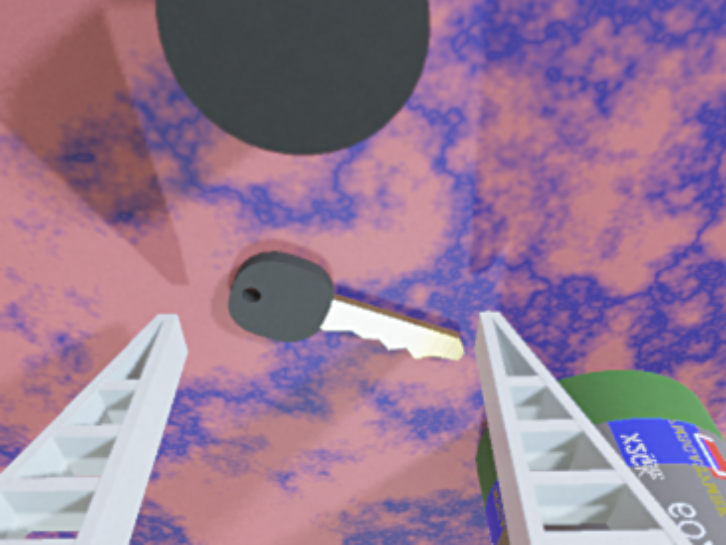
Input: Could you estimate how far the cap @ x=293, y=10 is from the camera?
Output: 6.7 cm
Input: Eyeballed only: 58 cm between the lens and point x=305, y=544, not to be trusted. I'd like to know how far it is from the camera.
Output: 19.1 cm
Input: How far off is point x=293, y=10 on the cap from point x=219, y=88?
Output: 1.3 cm
